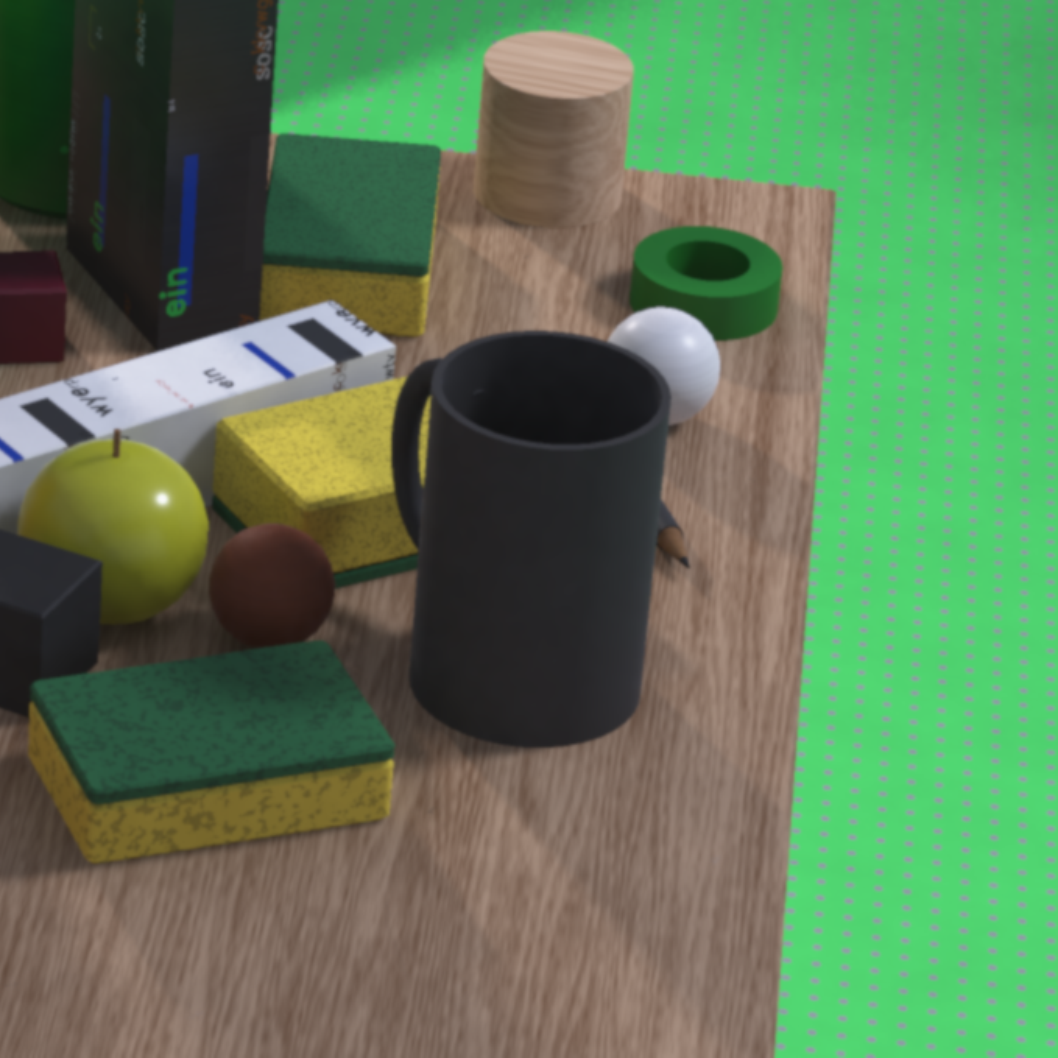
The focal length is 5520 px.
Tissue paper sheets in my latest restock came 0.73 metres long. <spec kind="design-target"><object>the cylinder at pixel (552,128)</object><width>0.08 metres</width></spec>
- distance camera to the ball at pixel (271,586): 1.84 metres.
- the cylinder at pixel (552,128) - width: 0.06 metres.
